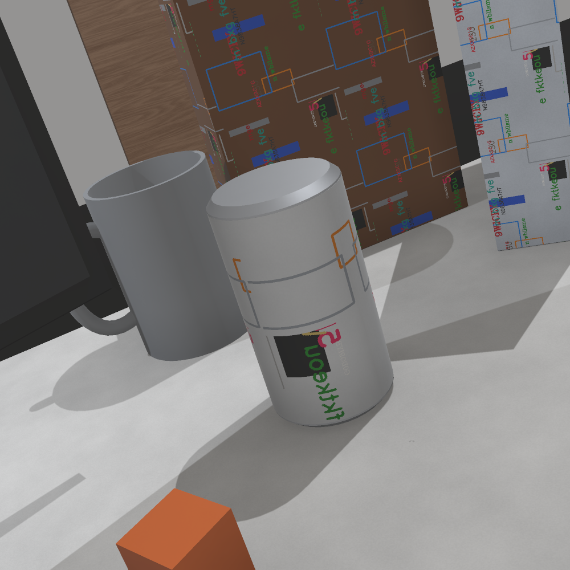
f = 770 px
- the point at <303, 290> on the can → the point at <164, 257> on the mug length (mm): 141
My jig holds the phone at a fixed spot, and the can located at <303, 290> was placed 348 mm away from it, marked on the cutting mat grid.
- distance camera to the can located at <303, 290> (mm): 348
